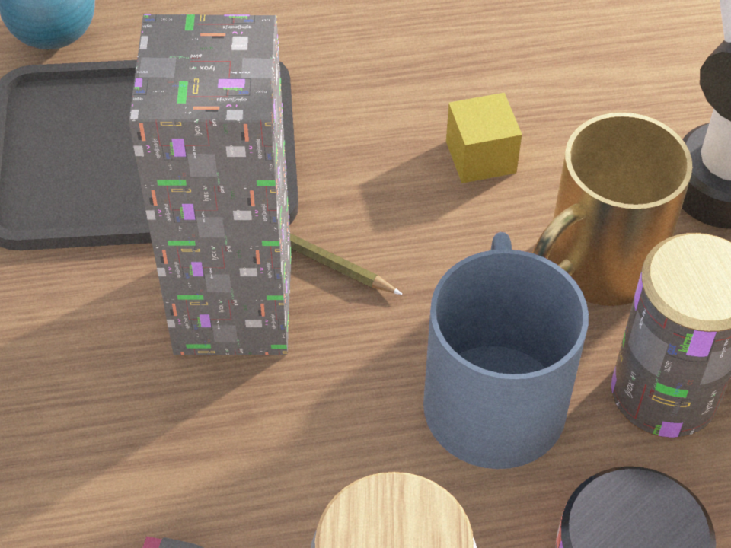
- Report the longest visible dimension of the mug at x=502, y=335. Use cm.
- Approximately 13 centimetres
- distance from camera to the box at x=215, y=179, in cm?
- Approximately 73.7 centimetres
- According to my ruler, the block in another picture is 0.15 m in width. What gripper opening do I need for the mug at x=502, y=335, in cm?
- Approximately 8.4 centimetres
